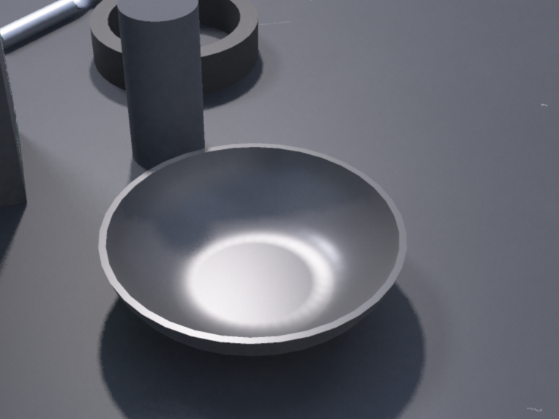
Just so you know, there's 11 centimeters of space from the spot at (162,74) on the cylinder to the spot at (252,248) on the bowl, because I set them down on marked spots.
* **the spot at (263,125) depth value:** 63.7 centimeters
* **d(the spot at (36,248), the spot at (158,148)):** 9.5 centimeters
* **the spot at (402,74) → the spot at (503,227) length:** 16.9 centimeters
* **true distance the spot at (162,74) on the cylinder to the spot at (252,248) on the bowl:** 11 centimeters
